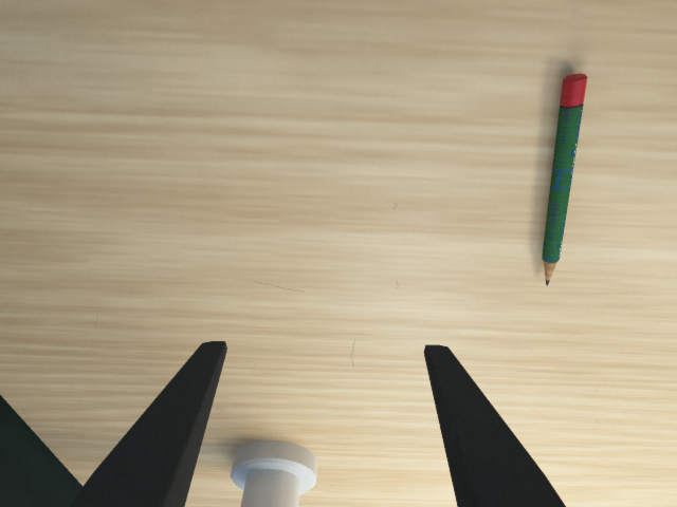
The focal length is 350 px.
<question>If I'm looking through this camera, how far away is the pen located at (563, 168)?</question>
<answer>6.9 inches</answer>
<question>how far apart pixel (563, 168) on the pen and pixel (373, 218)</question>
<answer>3.9 inches</answer>
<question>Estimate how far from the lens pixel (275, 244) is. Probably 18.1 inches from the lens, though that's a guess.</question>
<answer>8.5 inches</answer>
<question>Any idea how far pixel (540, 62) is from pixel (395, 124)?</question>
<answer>2.7 inches</answer>
